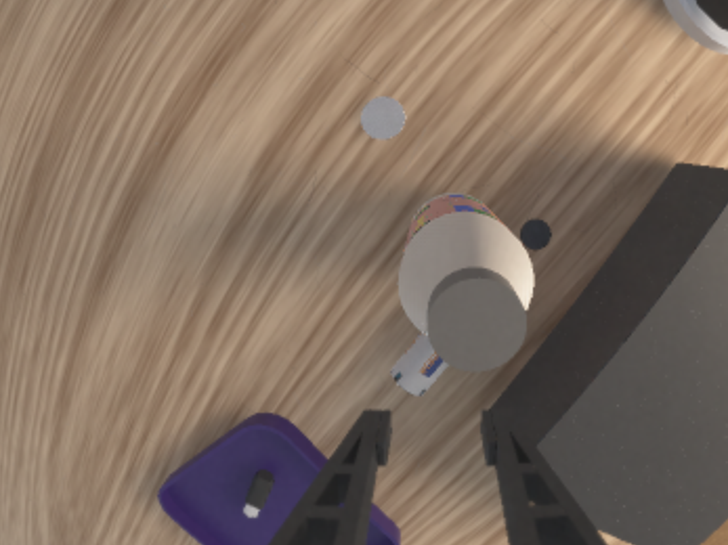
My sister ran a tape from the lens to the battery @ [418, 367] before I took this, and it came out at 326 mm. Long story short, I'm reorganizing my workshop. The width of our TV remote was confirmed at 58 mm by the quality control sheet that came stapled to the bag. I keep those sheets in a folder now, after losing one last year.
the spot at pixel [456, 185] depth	320 mm.
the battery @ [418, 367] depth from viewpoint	326 mm.
